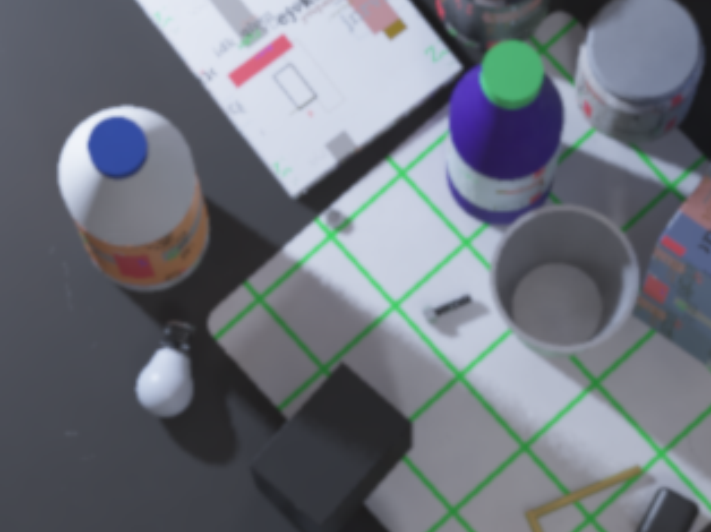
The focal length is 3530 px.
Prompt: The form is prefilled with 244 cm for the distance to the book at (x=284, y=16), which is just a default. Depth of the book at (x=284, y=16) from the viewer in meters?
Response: 1.96

